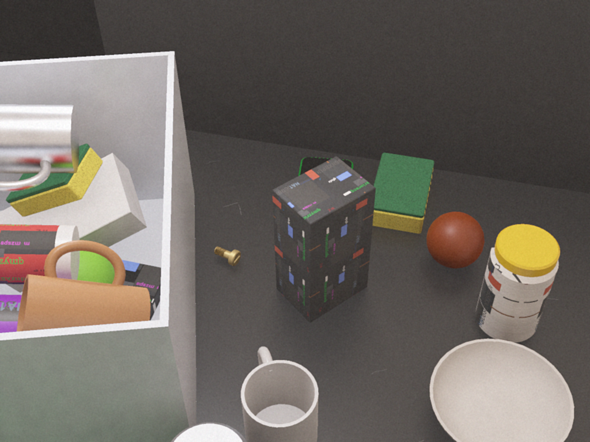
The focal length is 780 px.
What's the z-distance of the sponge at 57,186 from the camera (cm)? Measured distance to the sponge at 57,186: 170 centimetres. 170 centimetres
